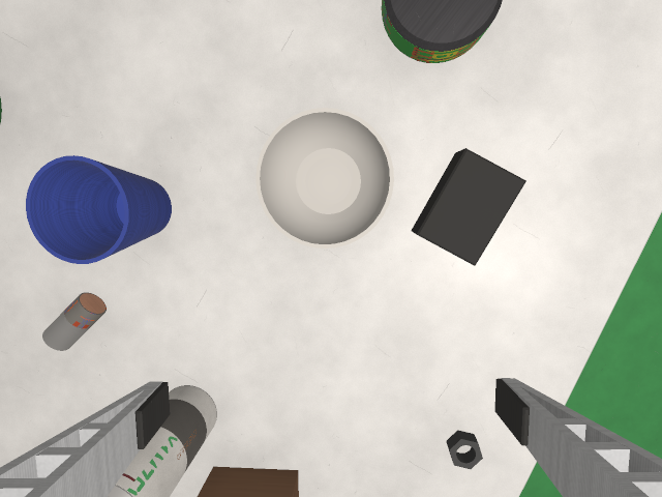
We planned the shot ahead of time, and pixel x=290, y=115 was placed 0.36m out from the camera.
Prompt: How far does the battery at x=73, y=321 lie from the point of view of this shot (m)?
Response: approximately 0.37m

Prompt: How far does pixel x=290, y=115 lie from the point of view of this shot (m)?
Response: 0.36m

